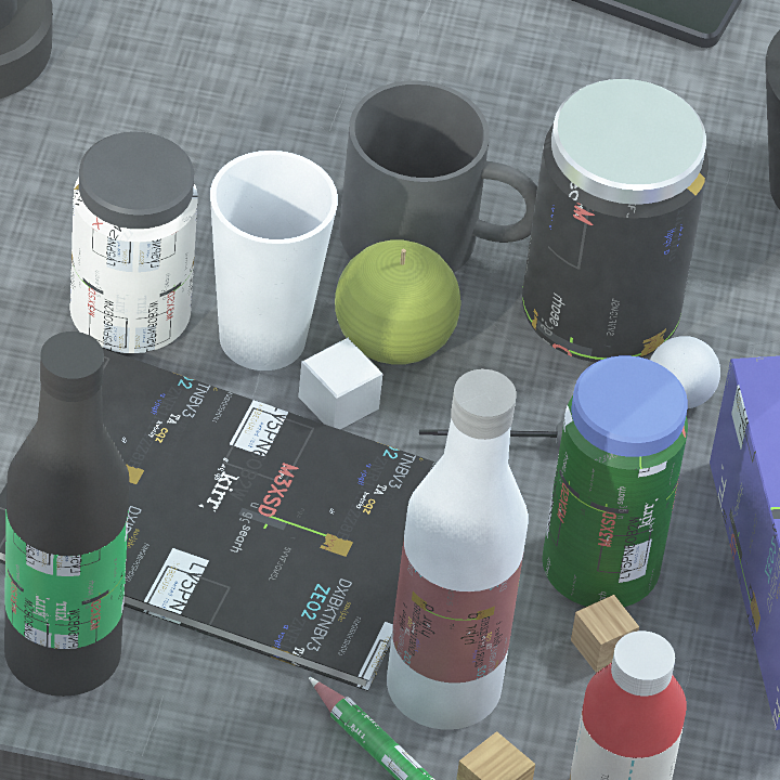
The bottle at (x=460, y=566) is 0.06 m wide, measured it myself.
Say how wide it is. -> Edge to edge, the bottle at (x=460, y=566) spans 0.06 m.
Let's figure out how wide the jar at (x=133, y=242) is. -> Measured across, the jar at (x=133, y=242) comes to 0.07 m.
